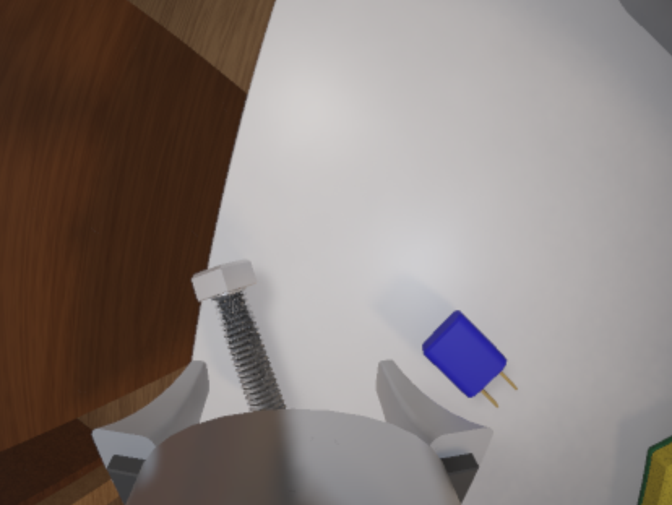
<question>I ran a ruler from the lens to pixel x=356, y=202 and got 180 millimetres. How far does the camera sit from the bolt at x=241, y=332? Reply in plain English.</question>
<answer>The camera is 172 millimetres from the bolt at x=241, y=332.</answer>
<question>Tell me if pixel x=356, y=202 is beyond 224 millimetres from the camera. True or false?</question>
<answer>False.</answer>
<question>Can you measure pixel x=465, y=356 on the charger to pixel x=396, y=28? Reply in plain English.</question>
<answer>I get 174 millimetres.</answer>
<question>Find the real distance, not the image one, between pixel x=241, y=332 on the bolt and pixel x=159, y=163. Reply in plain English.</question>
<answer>I get 545 millimetres.</answer>
